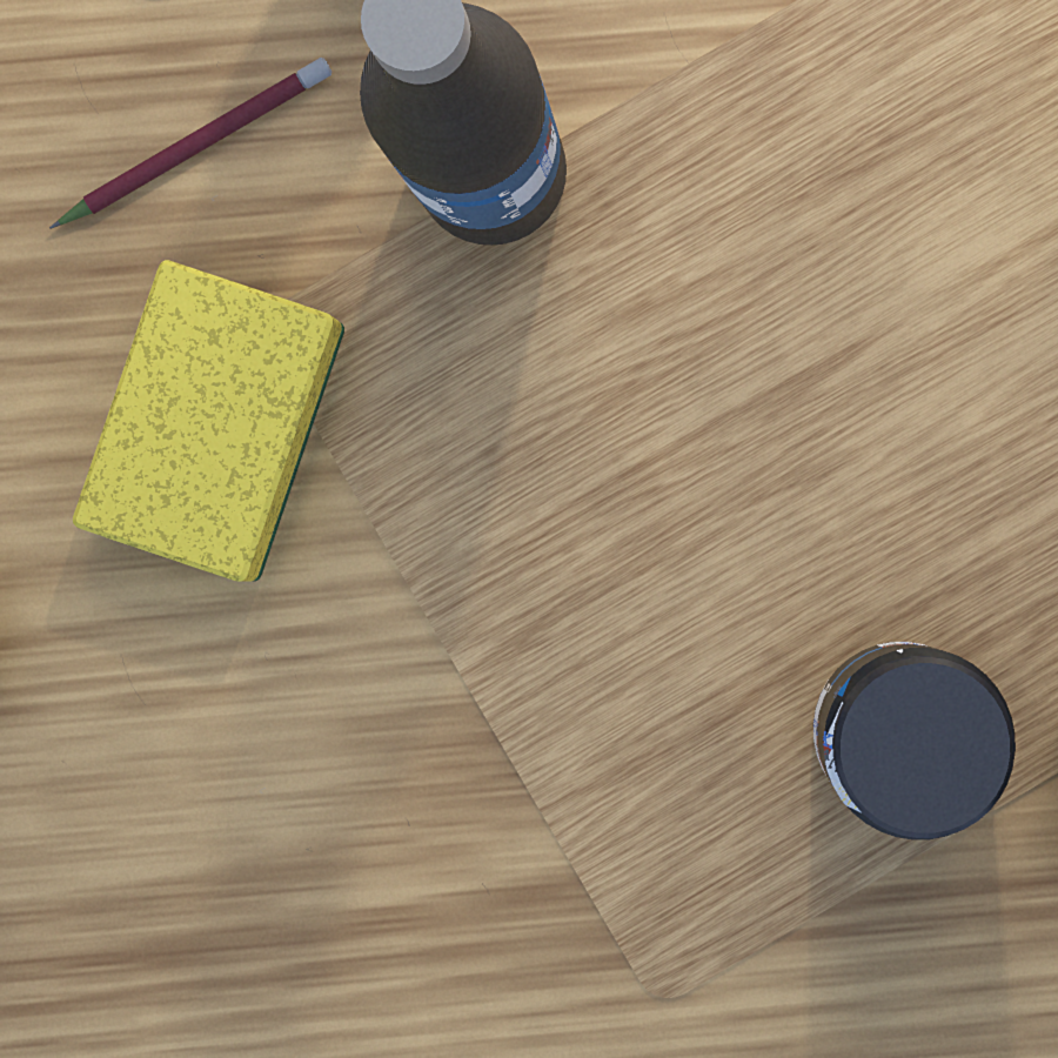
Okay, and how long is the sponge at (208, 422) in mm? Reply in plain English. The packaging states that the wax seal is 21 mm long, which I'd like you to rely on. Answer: Along its longest axis, the sponge at (208, 422) measures 107 mm.
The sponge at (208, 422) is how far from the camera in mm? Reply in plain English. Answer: The distance between the lens and the sponge at (208, 422) is 829 mm.
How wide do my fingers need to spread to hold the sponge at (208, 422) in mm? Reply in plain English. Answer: In reality, the sponge at (208, 422) is 73 mm wide.
